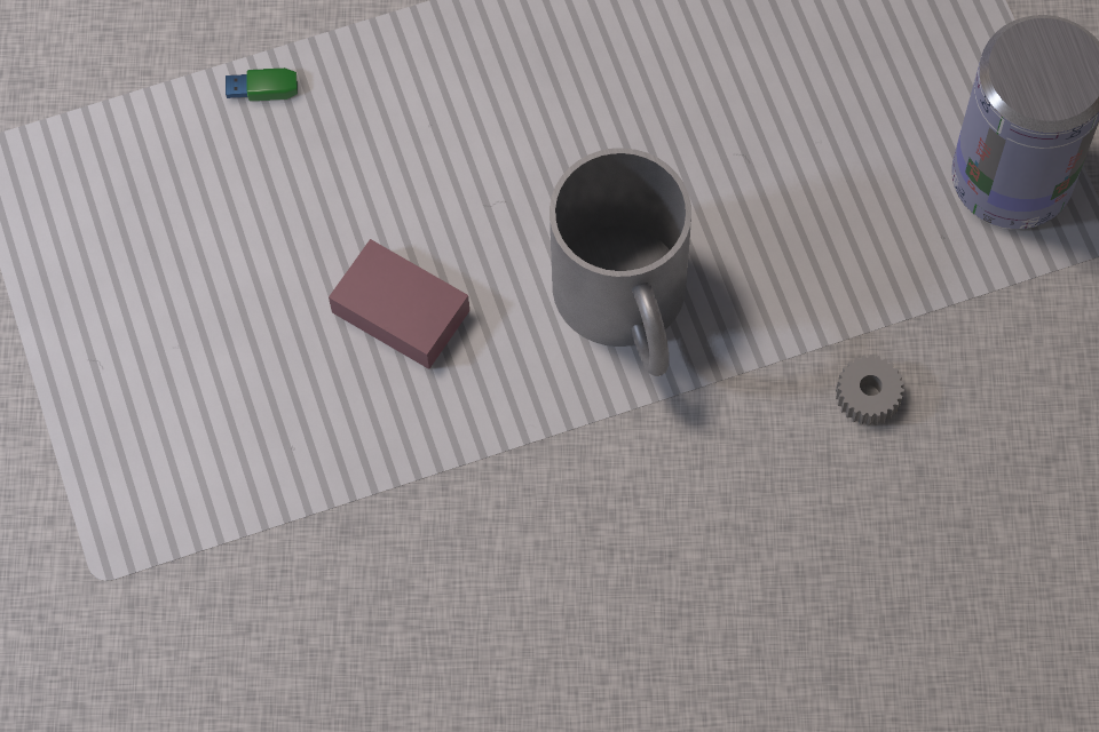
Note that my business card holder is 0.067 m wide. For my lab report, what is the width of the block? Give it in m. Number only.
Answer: 0.04
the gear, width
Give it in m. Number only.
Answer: 0.03
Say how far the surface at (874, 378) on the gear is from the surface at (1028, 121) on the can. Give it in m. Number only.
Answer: 0.16
